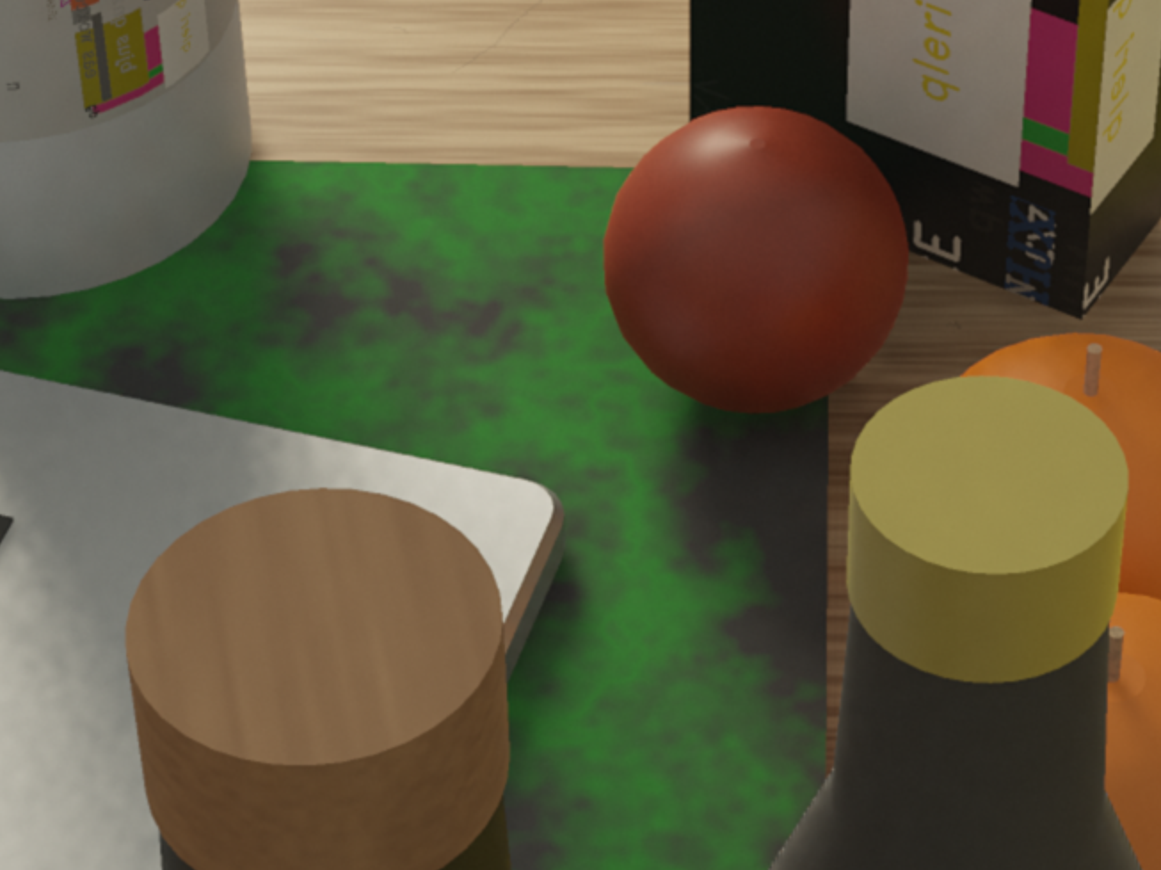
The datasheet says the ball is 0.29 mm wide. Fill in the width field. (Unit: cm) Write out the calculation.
0.29 mm can't be right, so I'll go by the picture.
Depth ≈ 75.1 cm
Opposite edges: (605, 259), (907, 259)
Apparent size = 907 − 605 = 302 px
Focal length ≈ 4060 px
True size = depth × apparent size ÷ focal length = 75.1 × 302 ÷ 4060 = 5.6 cm
